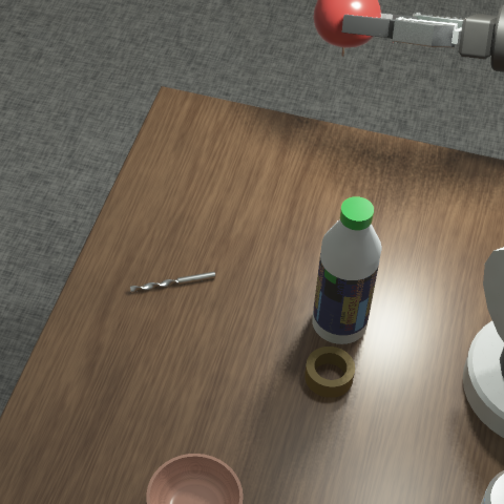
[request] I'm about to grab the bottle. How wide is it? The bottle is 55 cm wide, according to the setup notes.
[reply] That 55 cm doesn't fit this picture. I'd estimate 55 mm.
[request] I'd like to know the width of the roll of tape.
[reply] 47 mm
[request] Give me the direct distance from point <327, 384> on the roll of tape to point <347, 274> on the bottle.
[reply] 112 mm
